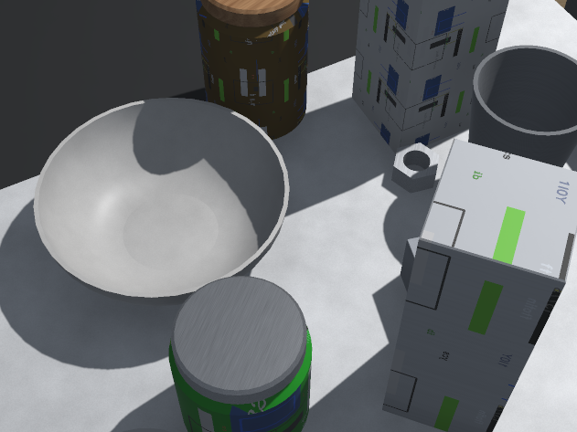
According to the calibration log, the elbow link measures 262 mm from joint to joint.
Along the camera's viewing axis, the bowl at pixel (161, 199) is 639 mm out.
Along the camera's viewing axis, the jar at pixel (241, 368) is 454 mm out.
